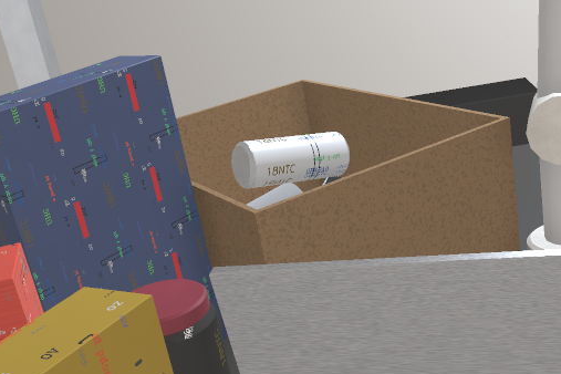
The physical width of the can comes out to 5 cm.
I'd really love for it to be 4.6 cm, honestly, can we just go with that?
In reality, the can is 5 cm wide.
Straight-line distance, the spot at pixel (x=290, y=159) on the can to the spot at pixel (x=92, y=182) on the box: 28.7 cm.
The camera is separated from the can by 99.6 cm.
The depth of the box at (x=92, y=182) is 76.2 cm.
